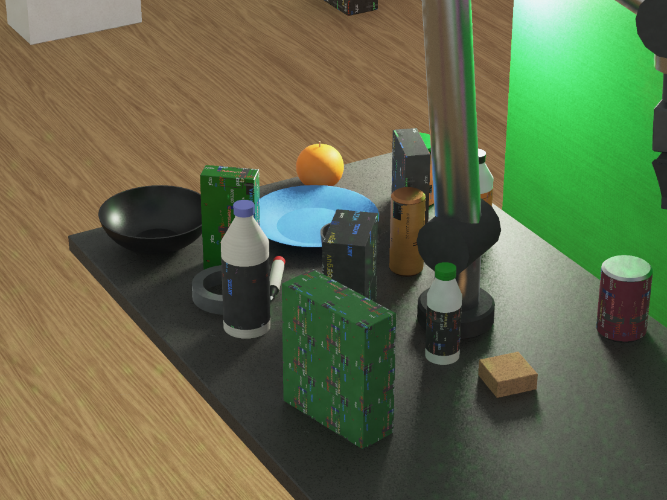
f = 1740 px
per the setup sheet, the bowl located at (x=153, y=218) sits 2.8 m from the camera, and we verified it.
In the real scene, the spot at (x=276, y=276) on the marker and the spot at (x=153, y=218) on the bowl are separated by 0.3 m, point to point.
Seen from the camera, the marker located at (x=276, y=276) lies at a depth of 2.6 m.
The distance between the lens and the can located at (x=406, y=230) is 2.6 m.
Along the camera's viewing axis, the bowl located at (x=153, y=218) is 2.8 m out.
